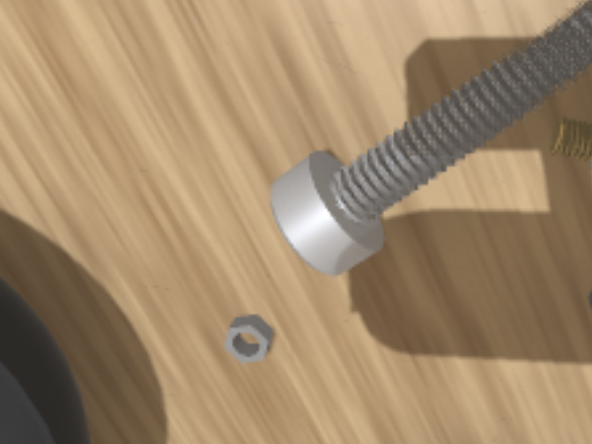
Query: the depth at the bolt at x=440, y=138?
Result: 19.8 cm
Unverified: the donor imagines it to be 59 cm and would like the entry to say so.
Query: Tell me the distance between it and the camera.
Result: 19.8 cm
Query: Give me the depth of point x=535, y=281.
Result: 23.8 cm
